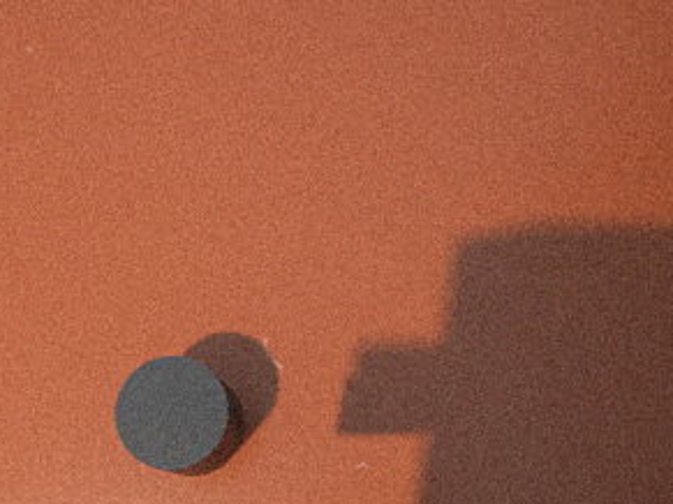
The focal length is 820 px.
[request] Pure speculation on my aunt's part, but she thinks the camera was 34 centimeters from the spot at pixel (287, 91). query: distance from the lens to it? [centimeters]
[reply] Approx. 26.2 centimeters.
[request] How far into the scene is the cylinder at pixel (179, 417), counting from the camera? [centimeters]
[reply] Approx. 20.5 centimeters.
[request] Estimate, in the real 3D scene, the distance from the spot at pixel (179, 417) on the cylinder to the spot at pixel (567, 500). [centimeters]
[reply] Approx. 10.9 centimeters.
